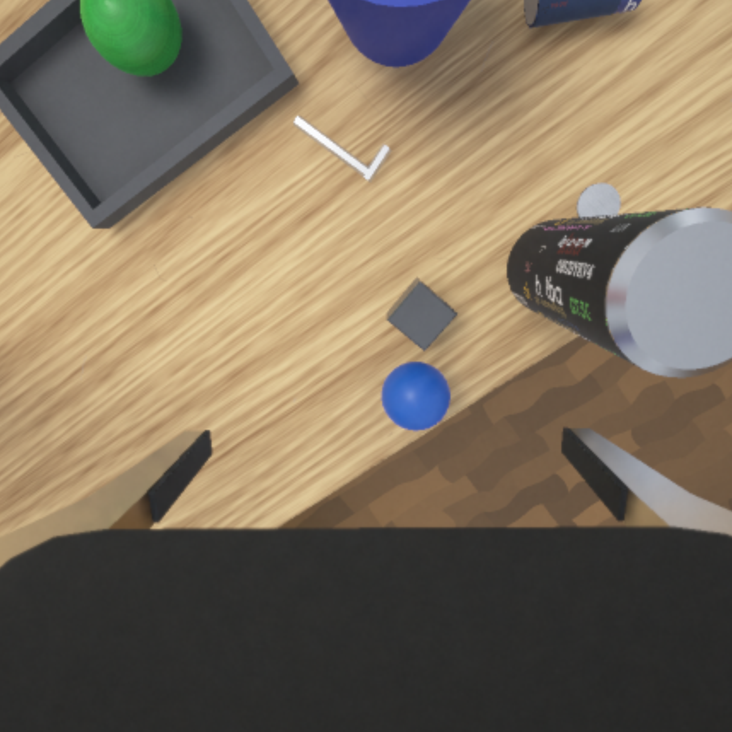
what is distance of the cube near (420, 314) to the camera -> Maybe 251 millimetres.
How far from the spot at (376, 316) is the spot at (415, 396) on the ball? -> My estimate is 58 millimetres.
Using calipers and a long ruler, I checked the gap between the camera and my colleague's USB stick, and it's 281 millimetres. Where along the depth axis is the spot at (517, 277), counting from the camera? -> The camera is 243 millimetres from the spot at (517, 277).
